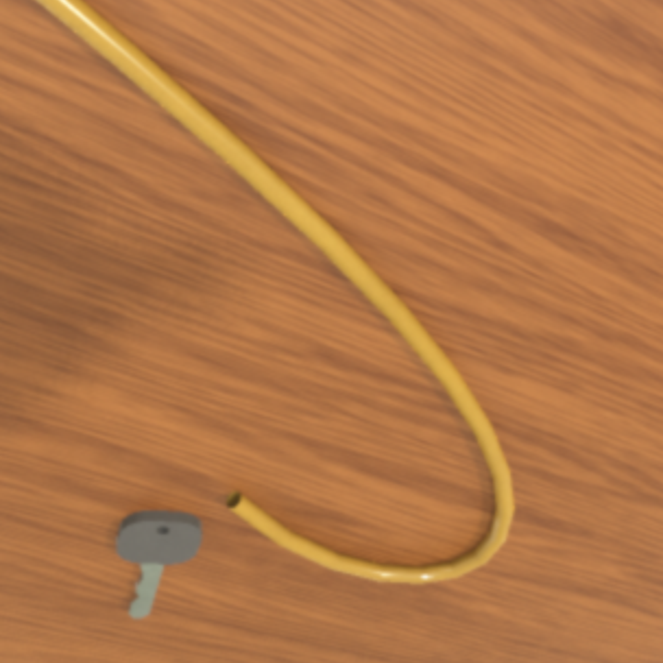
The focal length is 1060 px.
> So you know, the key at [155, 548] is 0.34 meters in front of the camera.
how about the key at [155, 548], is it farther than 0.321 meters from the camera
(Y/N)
Y.
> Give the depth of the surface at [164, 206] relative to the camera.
0.236 meters.
